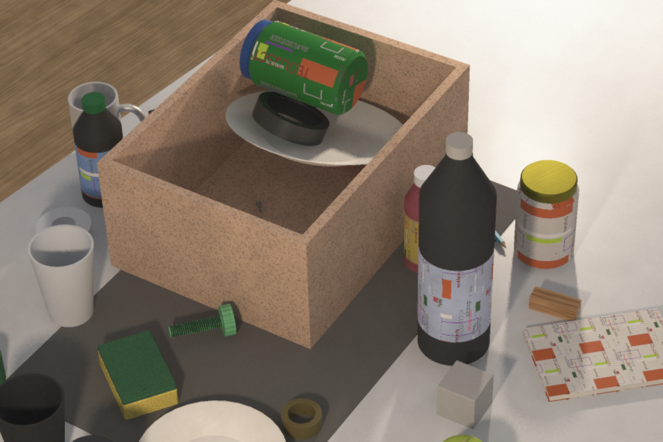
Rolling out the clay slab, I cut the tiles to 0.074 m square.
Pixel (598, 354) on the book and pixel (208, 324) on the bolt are 0.47 m apart.
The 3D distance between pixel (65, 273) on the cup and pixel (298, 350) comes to 0.29 m.
